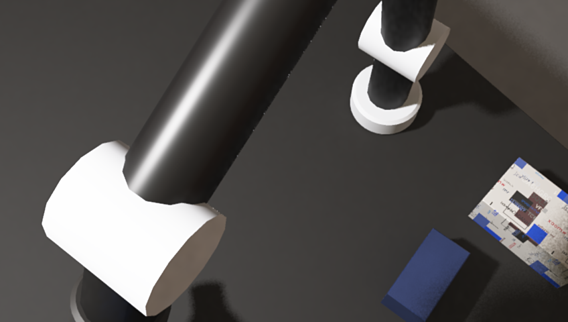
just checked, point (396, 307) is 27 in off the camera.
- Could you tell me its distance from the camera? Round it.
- 27 in.
